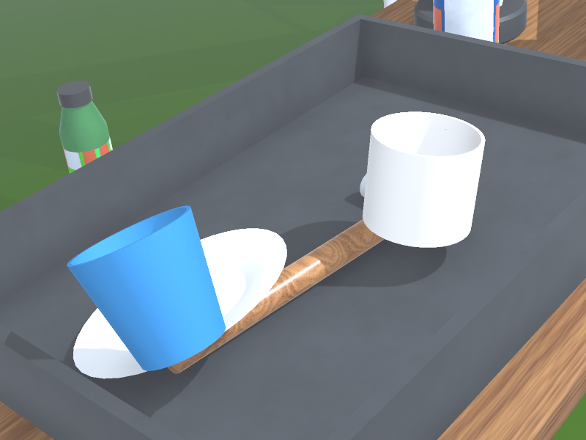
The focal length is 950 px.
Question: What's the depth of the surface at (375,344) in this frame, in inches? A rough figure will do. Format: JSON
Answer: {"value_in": 28}

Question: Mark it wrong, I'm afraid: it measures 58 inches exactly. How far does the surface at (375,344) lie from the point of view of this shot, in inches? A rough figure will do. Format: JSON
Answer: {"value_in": 58}

